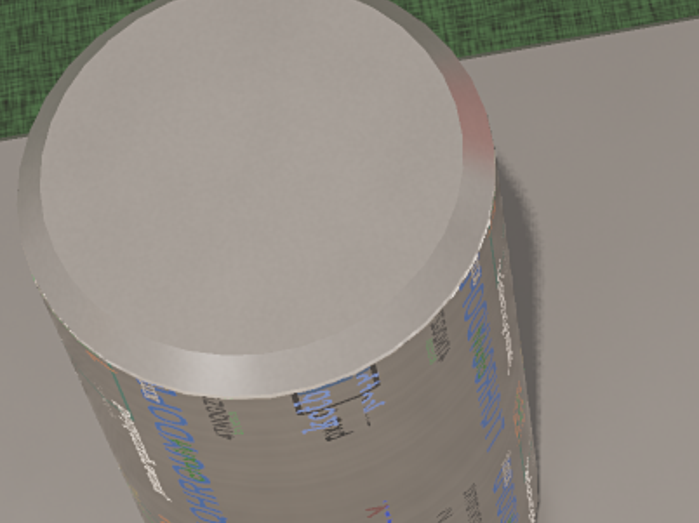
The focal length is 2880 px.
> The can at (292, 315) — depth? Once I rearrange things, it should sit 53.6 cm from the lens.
About 37.9 cm.
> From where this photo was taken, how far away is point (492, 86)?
About 53.3 cm.
